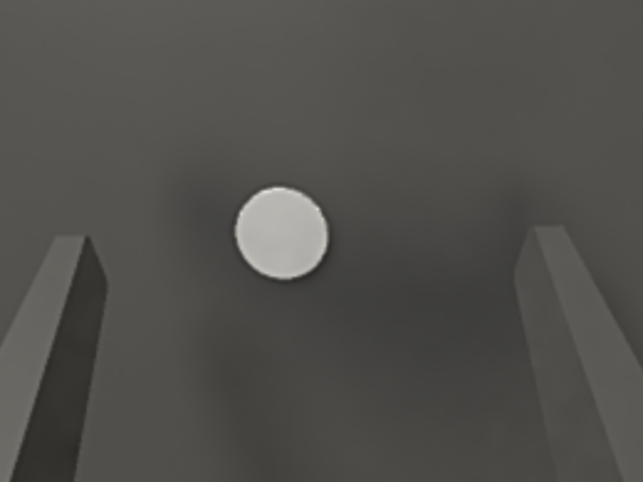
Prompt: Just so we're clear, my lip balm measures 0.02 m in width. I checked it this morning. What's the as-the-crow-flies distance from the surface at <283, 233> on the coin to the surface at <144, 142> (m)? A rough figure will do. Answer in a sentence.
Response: In the real scene, the surface at <283, 233> on the coin and the surface at <144, 142> are separated by 0.04 m, point to point.

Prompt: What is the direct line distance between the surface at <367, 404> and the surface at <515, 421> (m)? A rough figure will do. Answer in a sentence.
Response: From the surface at <367, 404> to the surface at <515, 421> it is 0.03 m.

